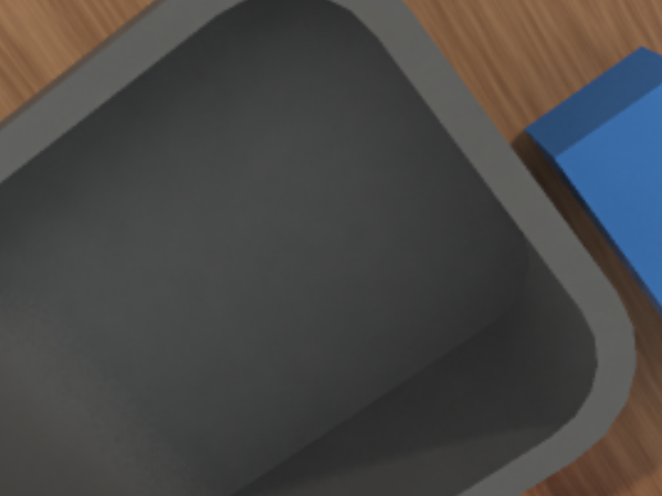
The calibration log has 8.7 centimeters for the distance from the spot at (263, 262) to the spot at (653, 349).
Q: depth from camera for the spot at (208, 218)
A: about 18.3 centimeters
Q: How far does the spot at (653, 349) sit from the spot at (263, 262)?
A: 8.7 centimeters
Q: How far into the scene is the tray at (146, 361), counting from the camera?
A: about 19.5 centimeters
